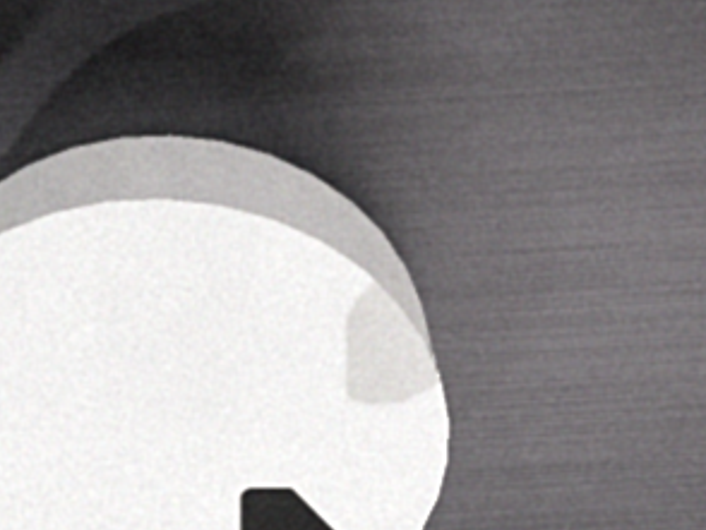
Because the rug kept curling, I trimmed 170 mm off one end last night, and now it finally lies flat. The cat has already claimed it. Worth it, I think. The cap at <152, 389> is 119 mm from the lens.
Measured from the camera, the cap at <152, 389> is 119 mm away.
